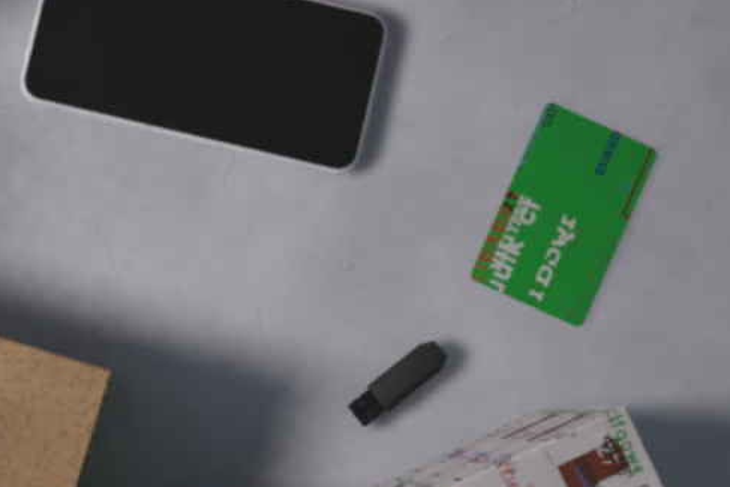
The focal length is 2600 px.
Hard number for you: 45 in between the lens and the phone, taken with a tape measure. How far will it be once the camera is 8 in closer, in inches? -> 37
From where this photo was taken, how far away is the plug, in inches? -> 44.6
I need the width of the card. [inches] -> 2.1
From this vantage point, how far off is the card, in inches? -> 45.2
